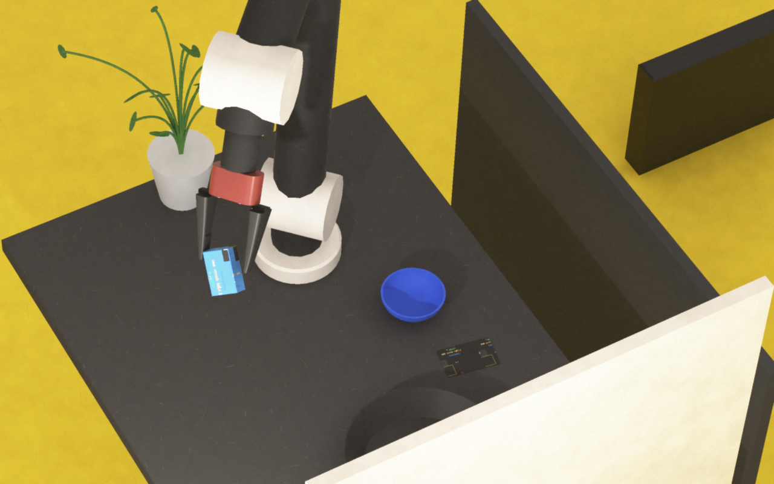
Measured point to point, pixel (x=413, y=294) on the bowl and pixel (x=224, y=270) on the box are 0.52 metres apart.
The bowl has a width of 0.1 metres.
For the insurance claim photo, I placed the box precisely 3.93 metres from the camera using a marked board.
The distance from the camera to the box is 3.93 metres.
